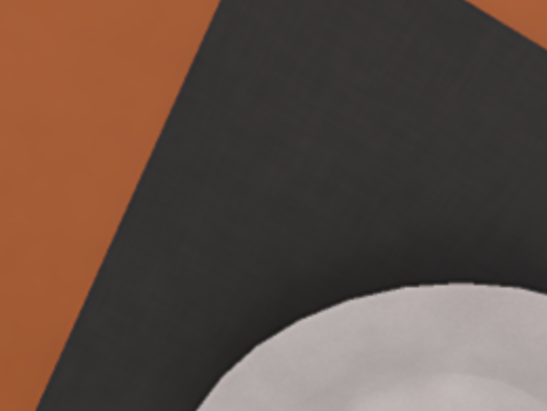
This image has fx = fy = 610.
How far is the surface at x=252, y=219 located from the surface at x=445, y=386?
7.2 centimetres.
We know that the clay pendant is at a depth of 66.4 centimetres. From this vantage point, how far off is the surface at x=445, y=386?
16.6 centimetres.
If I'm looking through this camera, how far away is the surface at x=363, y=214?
15.4 centimetres.
